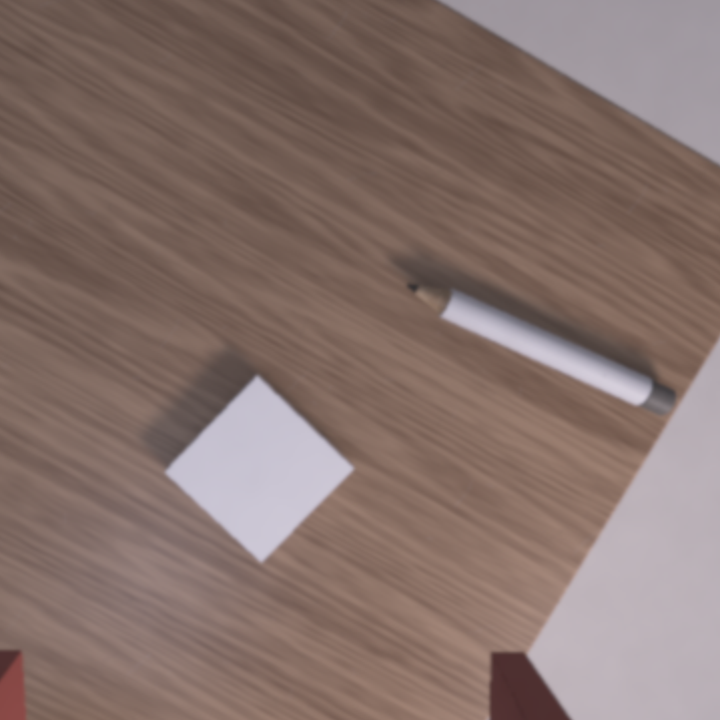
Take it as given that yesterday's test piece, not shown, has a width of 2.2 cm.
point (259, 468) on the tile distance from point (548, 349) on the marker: 13.4 cm
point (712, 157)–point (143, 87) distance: 117.3 cm
